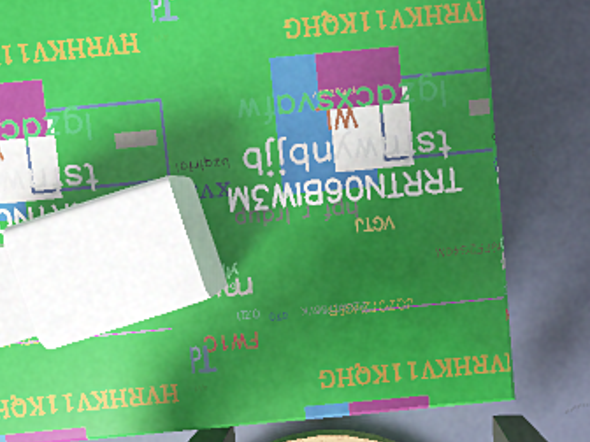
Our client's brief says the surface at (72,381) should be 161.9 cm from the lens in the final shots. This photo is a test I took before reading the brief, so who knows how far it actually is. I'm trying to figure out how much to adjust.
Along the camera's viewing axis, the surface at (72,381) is 11.5 cm out.
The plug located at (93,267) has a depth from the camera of 9.7 cm.
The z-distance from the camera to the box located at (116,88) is 11.1 cm.
